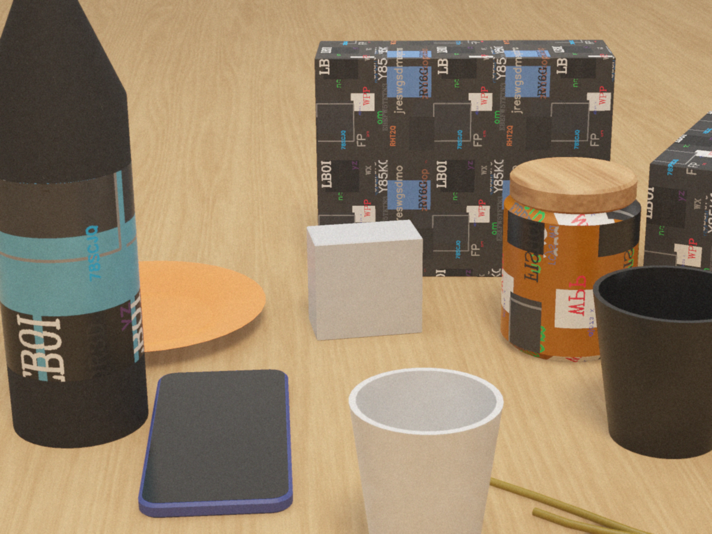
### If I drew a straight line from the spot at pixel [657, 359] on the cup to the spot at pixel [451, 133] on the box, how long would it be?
about 11.9 in

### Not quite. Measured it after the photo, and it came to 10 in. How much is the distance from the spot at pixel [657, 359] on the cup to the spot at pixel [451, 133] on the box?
10 in

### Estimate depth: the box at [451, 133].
about 31.8 in

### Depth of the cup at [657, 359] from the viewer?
about 23.4 in

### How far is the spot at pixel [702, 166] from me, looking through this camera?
about 29.1 in

